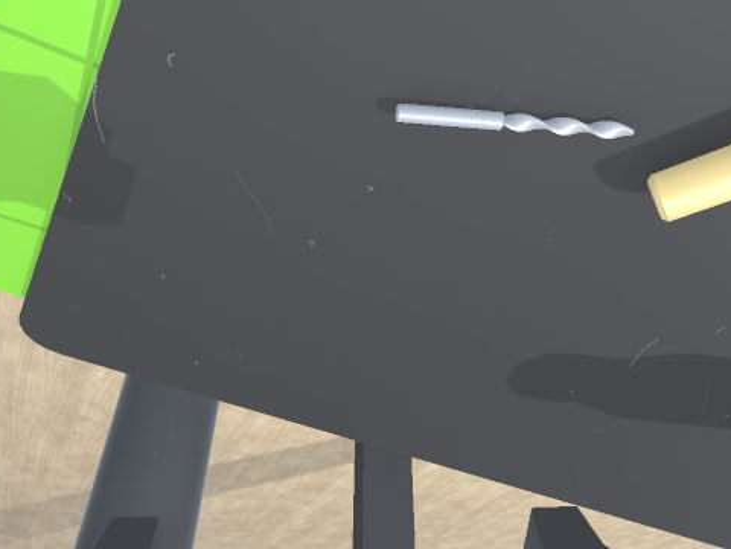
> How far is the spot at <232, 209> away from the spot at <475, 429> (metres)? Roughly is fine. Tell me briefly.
It's about 0.15 meters.
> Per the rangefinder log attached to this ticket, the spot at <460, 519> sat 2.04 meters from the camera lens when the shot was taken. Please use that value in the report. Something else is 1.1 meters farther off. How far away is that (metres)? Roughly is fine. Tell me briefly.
It works out to 3.14 meters.
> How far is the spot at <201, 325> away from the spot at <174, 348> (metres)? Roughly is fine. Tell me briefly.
0.02 meters
